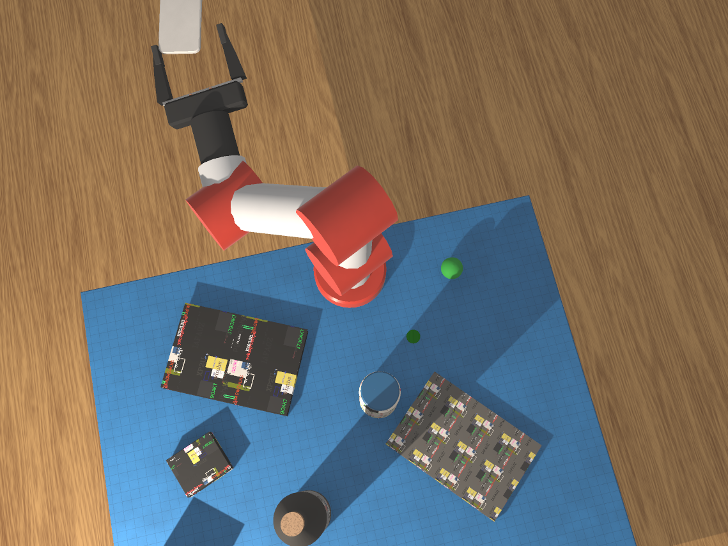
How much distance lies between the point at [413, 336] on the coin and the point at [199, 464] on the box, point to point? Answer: roughly 0.43 metres
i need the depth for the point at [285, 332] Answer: roughly 1.32 metres
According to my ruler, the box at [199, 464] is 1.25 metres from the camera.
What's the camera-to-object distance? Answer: 1.25 metres
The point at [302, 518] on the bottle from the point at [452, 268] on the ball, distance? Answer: roughly 0.54 metres
